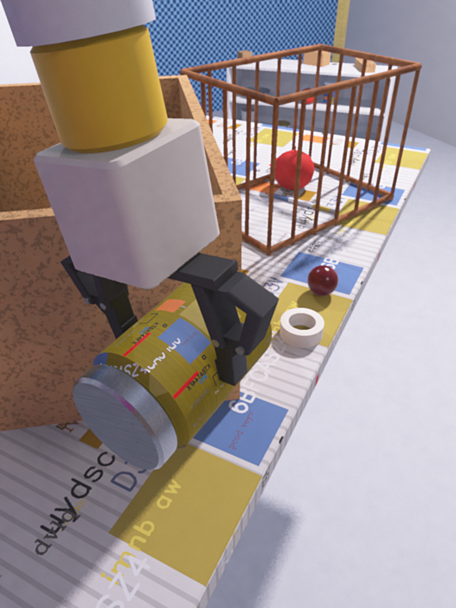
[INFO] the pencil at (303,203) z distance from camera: 0.84 meters
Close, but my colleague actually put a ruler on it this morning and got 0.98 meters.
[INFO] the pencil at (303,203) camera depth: 0.98 meters
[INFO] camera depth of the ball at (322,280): 0.71 meters
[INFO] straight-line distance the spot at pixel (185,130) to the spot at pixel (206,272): 0.08 meters
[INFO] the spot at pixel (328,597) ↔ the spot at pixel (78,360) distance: 1.22 meters
